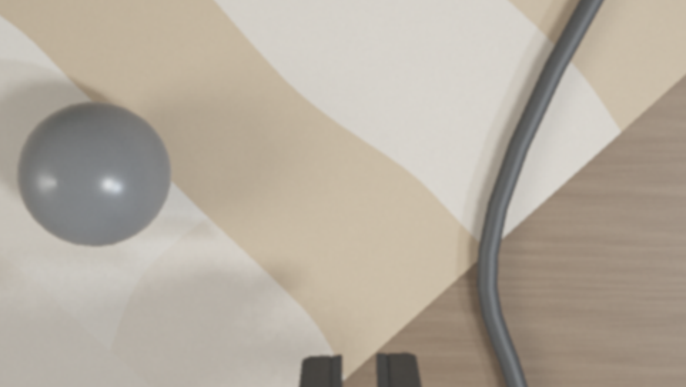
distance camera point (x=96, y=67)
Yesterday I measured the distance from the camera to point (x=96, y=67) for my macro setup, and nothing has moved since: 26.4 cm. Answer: 26.4 cm
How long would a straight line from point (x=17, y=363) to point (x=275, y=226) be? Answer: 10.6 cm
